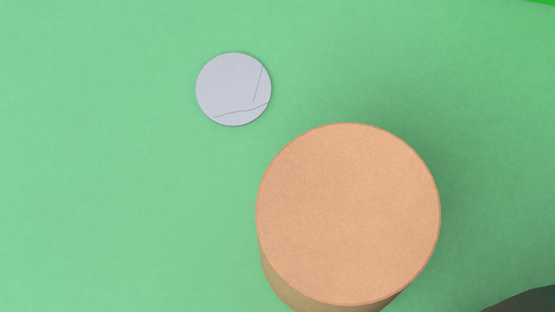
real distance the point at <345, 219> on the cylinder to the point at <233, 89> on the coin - 3.6 inches.
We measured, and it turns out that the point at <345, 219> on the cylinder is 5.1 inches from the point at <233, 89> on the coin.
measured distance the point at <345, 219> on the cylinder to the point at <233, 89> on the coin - 5.1 inches.
